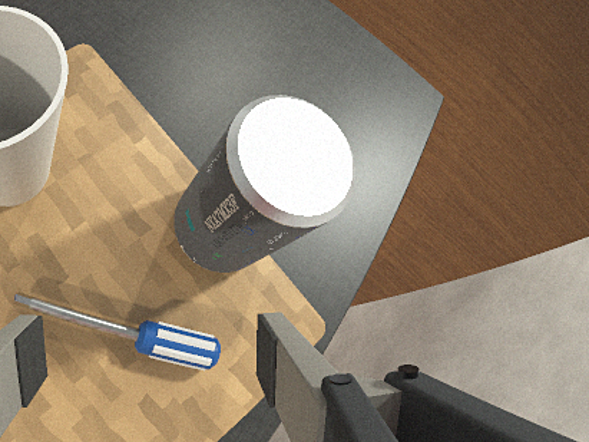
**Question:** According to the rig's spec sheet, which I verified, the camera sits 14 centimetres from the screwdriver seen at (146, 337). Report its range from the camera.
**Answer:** 14 centimetres

